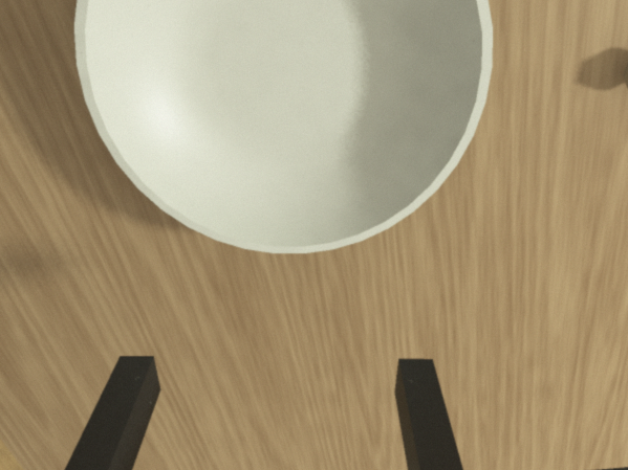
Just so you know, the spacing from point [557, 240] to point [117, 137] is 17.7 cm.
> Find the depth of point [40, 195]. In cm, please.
20.1 cm
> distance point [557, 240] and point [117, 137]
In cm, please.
17.7 cm
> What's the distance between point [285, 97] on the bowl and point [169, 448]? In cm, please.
21.6 cm
